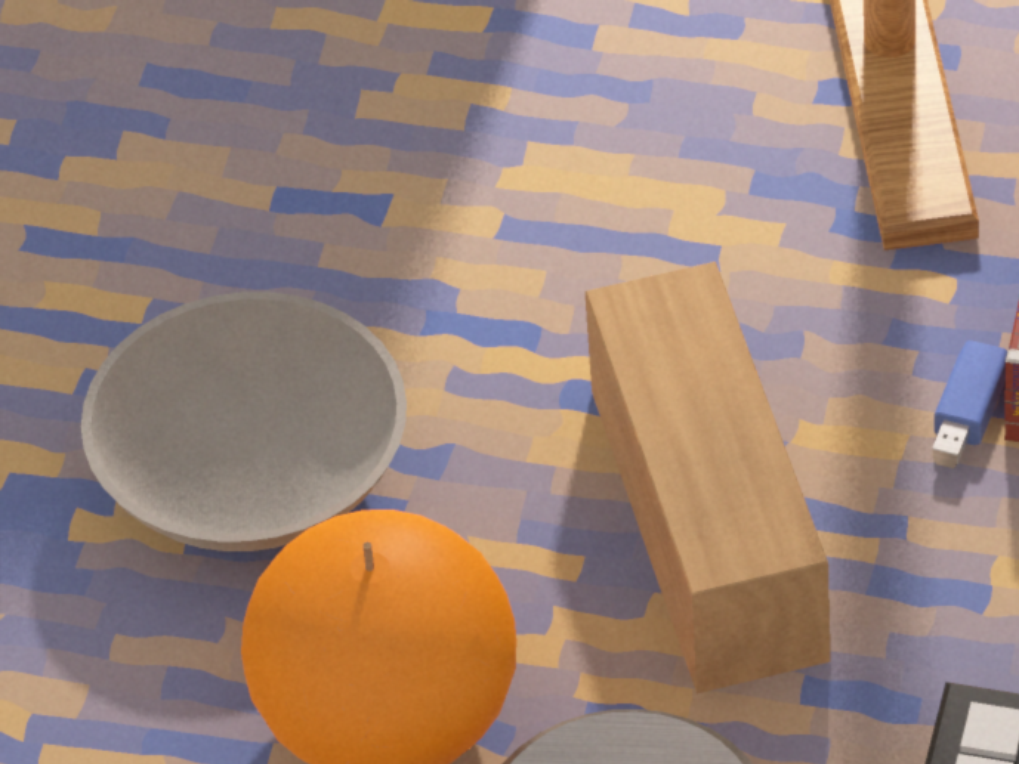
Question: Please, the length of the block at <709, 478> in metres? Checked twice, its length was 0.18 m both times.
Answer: 0.18 m

